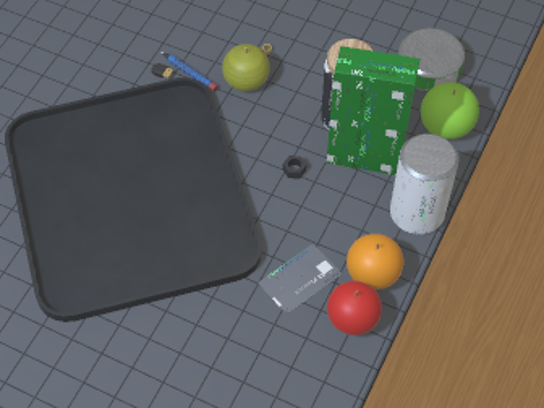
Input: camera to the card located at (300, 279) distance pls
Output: About 1.31 metres from the camera.
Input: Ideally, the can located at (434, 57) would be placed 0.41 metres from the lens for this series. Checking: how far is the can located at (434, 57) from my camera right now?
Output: Somewhere near 1.46 metres.
